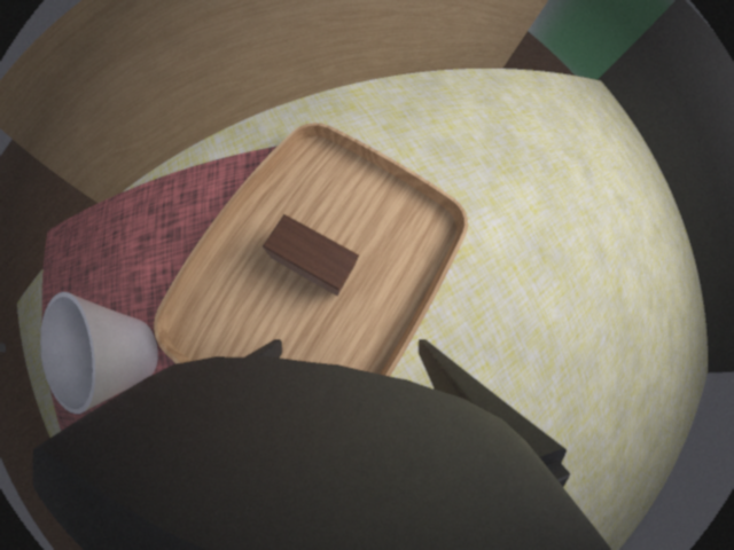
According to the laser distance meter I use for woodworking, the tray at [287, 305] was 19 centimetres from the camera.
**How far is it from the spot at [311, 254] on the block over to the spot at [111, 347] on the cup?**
15 centimetres.

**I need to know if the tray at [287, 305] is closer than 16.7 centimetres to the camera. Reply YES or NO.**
NO.

